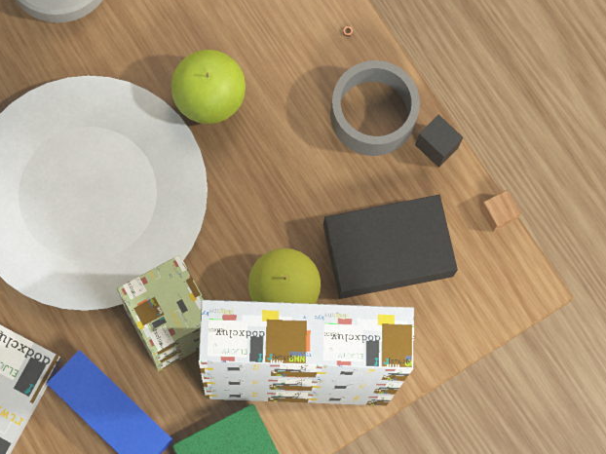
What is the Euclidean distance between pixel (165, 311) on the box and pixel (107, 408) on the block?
0.14 metres
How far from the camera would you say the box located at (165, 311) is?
1.65 metres
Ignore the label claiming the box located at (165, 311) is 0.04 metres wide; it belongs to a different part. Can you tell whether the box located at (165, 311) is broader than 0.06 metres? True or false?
true
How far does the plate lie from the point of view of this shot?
1.81 metres
